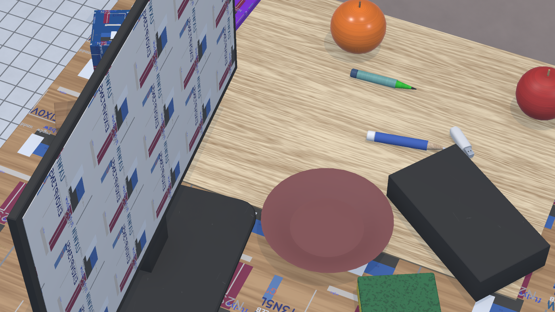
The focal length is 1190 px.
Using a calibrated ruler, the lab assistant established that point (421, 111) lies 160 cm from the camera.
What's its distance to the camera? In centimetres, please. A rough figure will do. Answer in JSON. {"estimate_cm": 160}
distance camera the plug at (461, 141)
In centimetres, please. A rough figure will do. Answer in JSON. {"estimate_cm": 155}
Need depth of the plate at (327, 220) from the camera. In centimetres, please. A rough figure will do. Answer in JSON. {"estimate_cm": 147}
